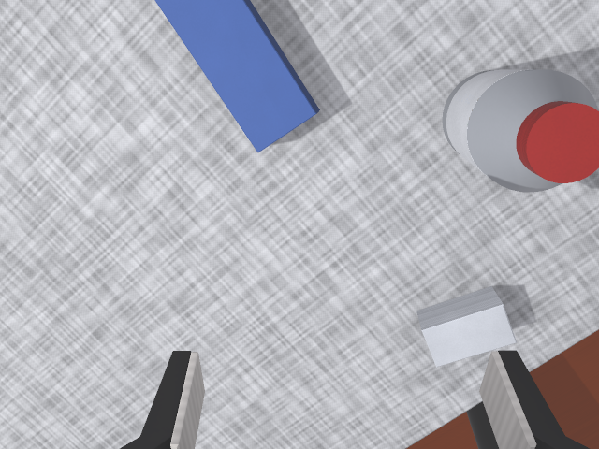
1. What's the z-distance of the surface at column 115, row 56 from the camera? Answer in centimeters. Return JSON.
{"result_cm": 31.9}
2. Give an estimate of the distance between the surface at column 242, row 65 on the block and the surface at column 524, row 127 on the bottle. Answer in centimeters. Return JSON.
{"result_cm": 15.4}
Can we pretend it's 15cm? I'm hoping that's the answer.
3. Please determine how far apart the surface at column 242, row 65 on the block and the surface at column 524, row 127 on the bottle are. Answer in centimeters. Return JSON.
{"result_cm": 15.4}
